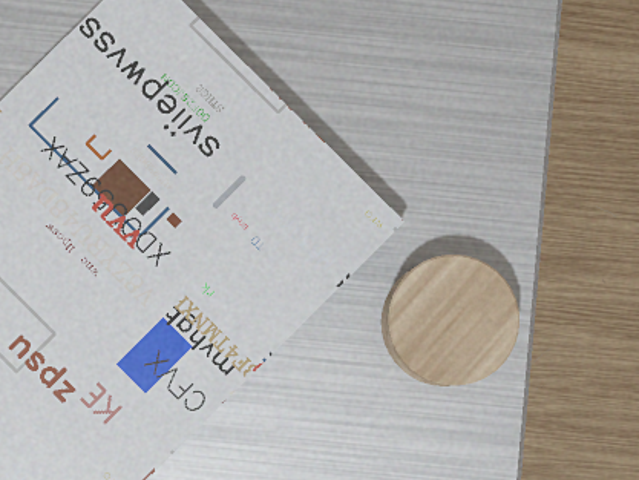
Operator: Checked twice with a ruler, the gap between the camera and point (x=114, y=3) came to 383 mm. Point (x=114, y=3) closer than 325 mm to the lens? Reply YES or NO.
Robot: NO
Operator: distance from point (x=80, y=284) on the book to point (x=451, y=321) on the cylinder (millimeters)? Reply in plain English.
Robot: 94 mm
